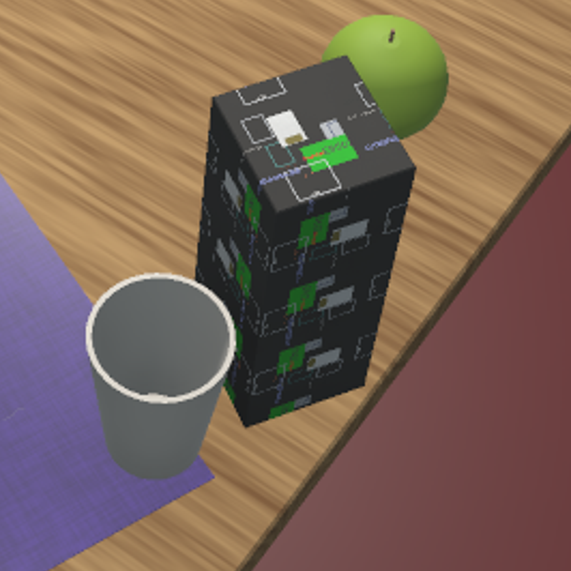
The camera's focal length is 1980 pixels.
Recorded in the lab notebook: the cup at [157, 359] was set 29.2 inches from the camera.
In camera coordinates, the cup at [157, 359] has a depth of 29.2 inches.
